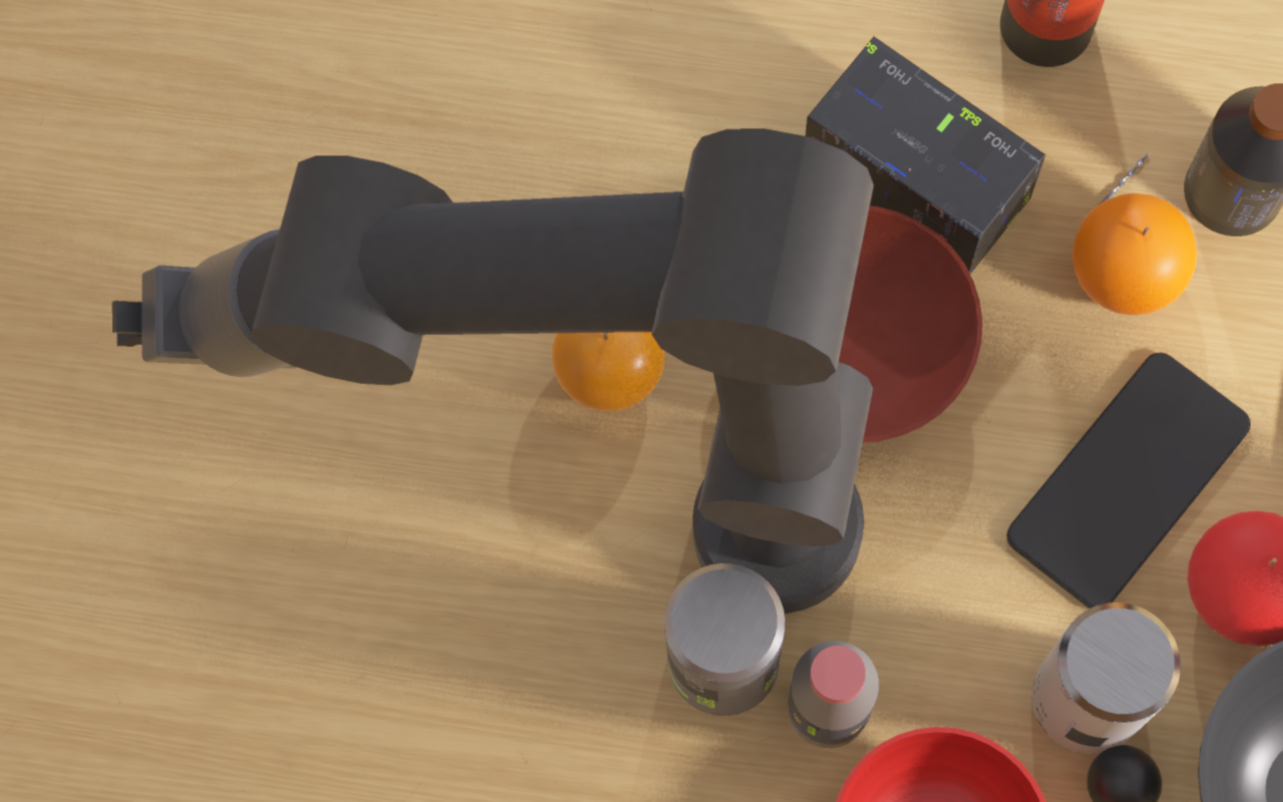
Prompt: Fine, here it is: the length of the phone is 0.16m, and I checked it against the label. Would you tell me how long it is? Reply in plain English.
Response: 0.16m.

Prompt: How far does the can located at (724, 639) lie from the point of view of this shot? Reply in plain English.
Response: 1.33m.

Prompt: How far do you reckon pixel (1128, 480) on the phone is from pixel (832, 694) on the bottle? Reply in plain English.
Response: Straight line: 0.26m.

